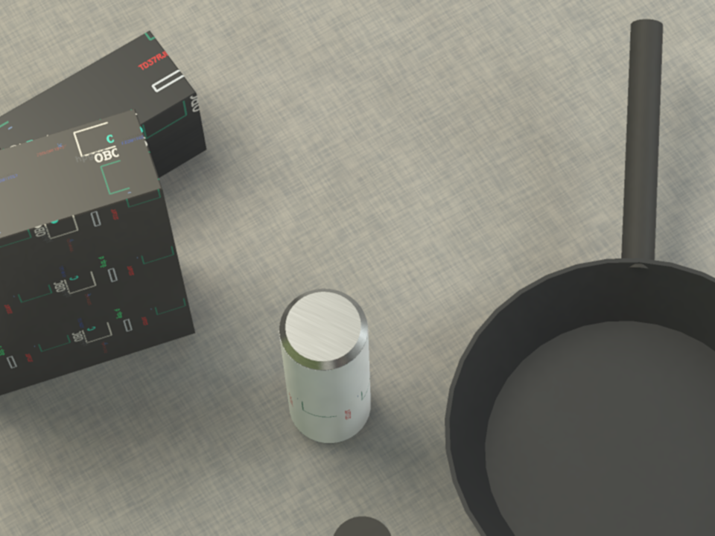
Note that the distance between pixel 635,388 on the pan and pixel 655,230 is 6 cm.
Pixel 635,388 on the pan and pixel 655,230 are 6 cm apart.
